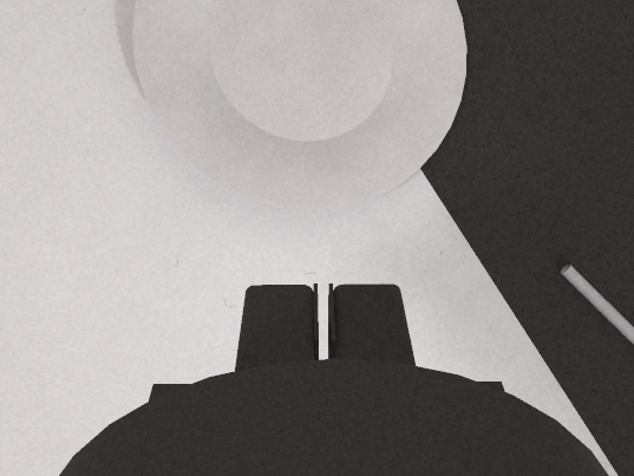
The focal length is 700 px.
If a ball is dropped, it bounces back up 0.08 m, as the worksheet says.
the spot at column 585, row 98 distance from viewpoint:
0.4 m
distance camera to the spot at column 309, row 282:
0.36 m
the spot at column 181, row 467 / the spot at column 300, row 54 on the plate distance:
0.32 m
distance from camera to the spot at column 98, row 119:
0.35 m
